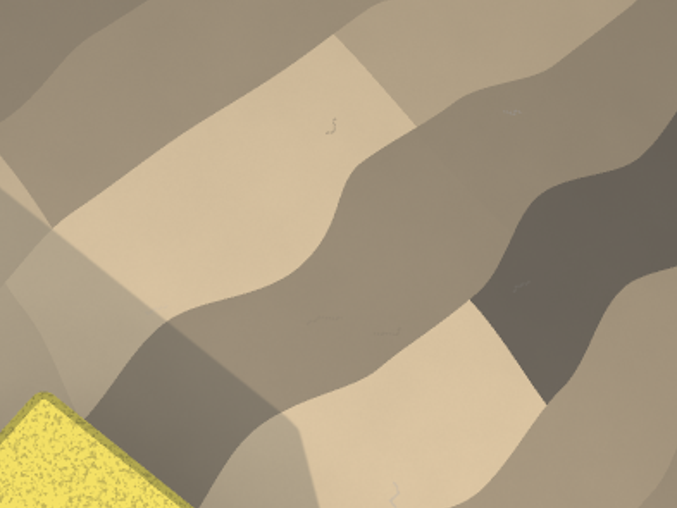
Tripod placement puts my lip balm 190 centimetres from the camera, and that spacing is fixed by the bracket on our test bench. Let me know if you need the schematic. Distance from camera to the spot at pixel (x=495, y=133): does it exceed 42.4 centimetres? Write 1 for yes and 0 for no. 0
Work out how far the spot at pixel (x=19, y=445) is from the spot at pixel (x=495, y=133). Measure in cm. About 16 centimetres.
